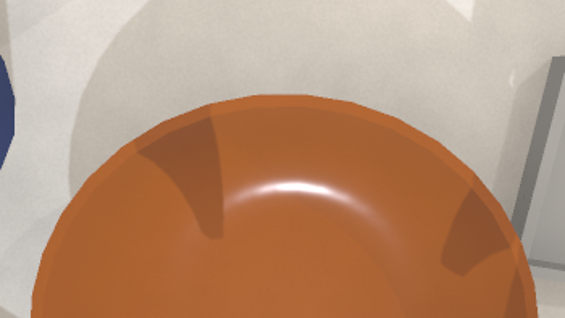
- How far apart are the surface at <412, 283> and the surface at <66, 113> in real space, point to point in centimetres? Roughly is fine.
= 12
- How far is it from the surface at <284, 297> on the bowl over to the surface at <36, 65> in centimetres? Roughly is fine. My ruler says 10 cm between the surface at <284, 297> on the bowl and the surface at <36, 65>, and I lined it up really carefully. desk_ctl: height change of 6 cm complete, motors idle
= 10
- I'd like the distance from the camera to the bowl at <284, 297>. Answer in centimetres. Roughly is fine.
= 17
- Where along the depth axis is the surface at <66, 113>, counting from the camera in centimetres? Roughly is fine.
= 17
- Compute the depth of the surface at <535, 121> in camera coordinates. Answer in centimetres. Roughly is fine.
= 16
